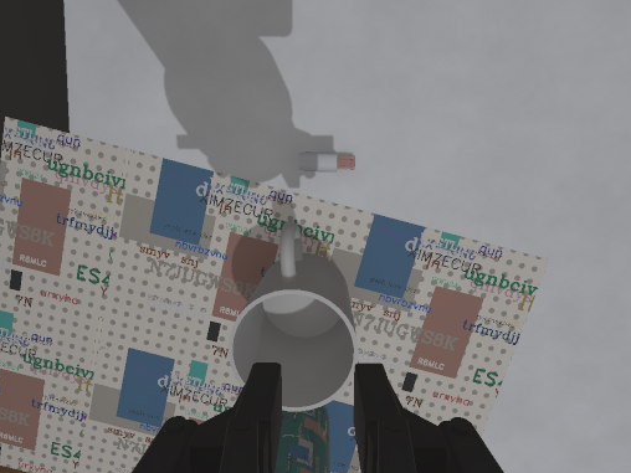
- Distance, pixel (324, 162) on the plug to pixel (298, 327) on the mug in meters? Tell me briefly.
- Roughly 0.154 metres.
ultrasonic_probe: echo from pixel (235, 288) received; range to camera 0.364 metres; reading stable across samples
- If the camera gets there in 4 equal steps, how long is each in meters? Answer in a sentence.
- That comes to 0.091 metres.
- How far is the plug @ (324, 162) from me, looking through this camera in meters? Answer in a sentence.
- It's 0.326 metres away.
